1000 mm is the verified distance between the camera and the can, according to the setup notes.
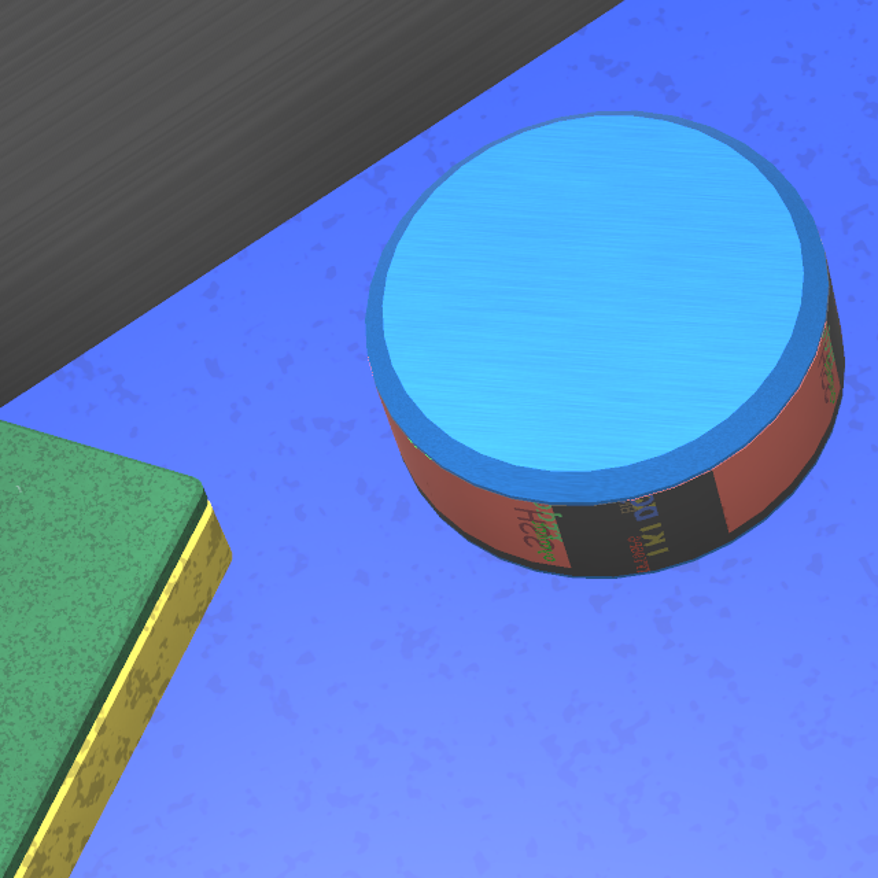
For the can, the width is 100 mm.
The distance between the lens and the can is 1000 mm.
